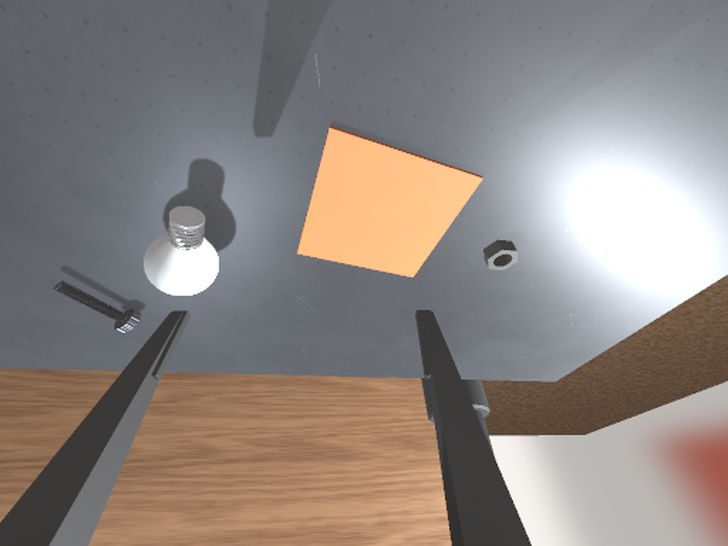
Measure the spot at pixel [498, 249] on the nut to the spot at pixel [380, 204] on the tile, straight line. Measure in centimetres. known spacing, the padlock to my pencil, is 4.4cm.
8.8

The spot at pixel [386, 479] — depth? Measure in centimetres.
55.2

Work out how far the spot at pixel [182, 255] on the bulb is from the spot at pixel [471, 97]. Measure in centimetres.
16.6

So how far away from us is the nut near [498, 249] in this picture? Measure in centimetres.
20.1

